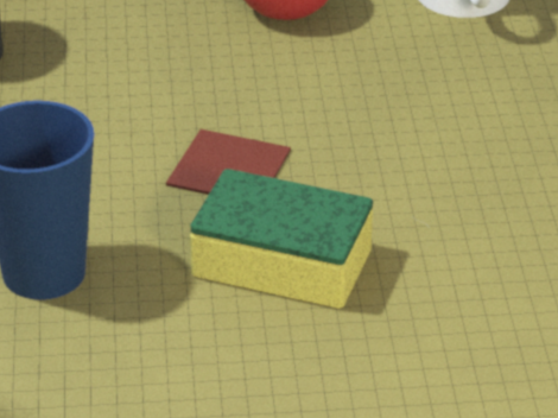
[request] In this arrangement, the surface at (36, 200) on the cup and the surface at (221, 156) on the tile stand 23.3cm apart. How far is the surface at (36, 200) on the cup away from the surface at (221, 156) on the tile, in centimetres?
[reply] 23.3
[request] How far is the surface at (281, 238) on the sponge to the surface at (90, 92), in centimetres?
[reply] 29.7
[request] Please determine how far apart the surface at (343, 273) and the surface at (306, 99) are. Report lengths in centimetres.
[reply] 26.4
